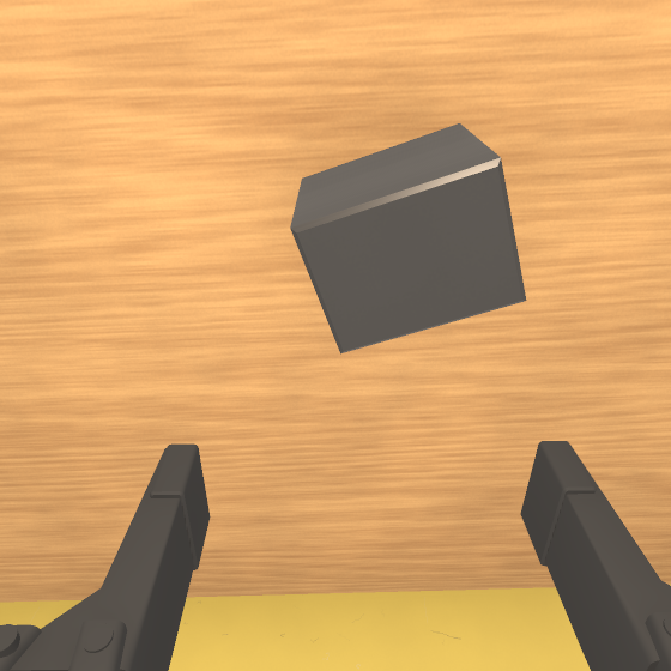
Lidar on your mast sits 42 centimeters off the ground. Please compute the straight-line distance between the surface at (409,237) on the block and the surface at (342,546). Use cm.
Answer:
Straight line: 18.4 centimeters.
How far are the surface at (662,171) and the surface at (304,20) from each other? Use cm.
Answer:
Estimated: 11.8 centimeters.
